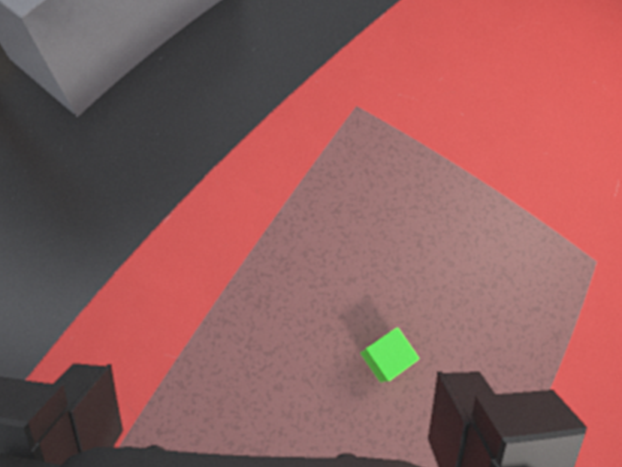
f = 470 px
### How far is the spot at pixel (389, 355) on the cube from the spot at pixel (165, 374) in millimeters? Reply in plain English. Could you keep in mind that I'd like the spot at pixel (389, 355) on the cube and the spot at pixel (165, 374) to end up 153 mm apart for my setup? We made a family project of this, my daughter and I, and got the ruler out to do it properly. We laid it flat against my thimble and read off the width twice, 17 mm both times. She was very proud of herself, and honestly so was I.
The vector from the spot at pixel (389, 355) on the cube to the spot at pixel (165, 374) has a length of 211 mm.

